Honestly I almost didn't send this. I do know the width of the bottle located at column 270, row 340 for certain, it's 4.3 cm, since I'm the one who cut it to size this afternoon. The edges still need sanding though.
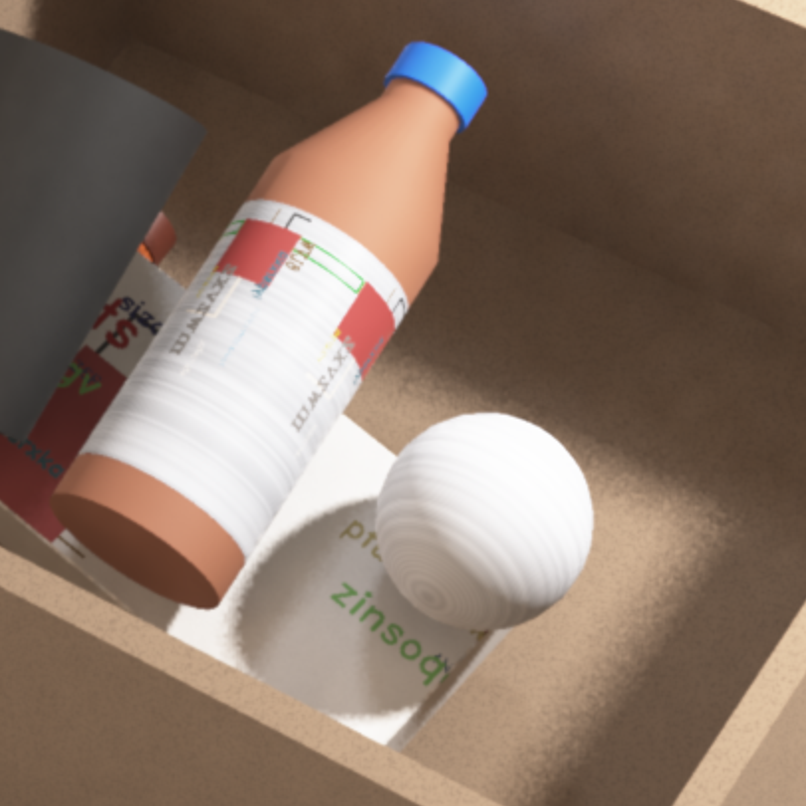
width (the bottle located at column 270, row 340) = 4.3 cm
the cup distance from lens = 85.3 cm
